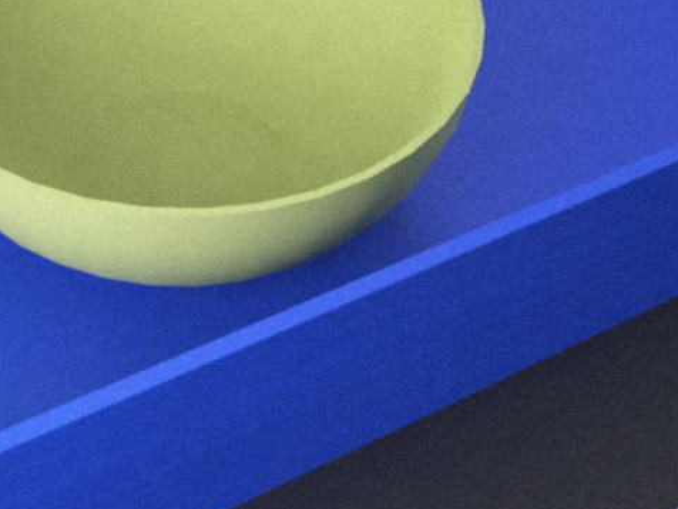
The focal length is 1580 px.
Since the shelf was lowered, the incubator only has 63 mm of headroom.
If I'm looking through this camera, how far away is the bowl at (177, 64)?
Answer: about 597 mm
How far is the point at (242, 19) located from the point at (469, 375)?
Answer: about 178 mm
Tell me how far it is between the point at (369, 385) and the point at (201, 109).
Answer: about 158 mm
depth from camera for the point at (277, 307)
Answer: about 527 mm
